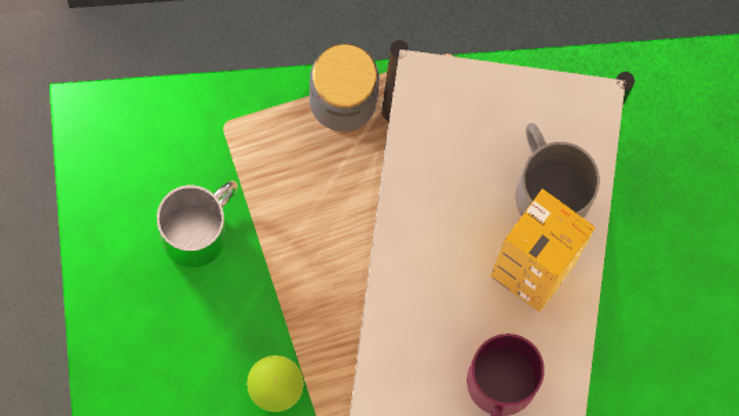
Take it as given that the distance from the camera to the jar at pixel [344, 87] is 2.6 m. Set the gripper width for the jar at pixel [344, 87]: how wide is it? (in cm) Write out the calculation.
Depth = 260.0 cm (your figure)
Edge pixels: (310, 88), (377, 88)
Span in the image = 377 - 310 = 67 px
Focal length ≈ 2700 px
True span = depth × span in the image / focal length = 260.0 × 67 / 2700 = 6.5 cm
